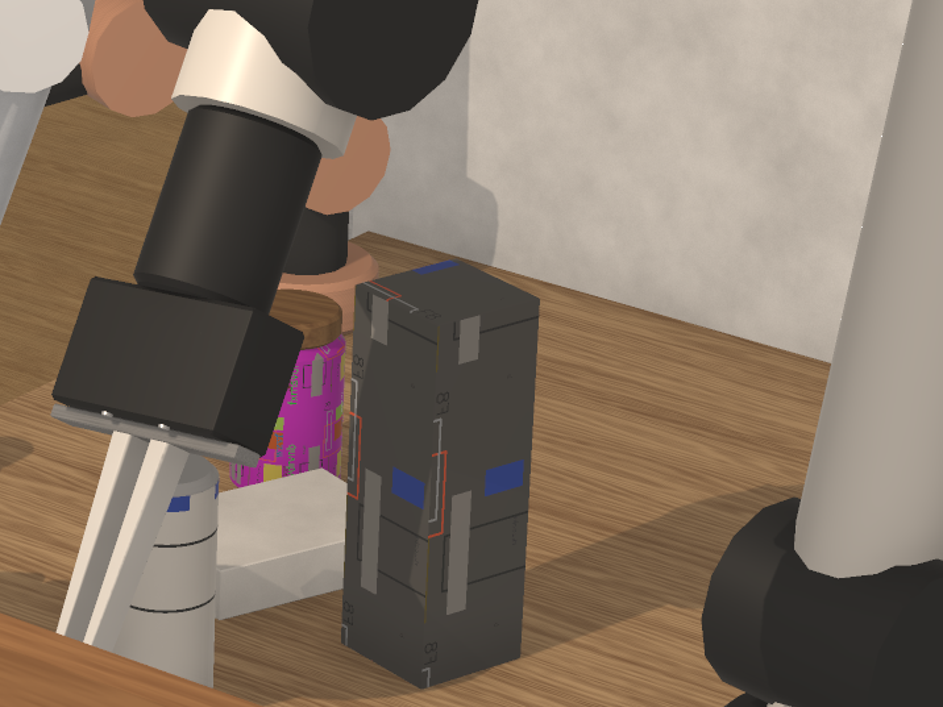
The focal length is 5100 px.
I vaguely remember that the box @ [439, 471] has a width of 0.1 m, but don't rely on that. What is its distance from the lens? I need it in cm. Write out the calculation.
Real size ~ 9.3 cm
Edge pixels: (348, 470), (530, 477)
Size in pixels = sqrt((530 - 348)**2 + (477 - 470)**2) = 182 px
Distance = focal length * real size / size in pixels = 5100 * 9.3 / 182 = 260.6 cm
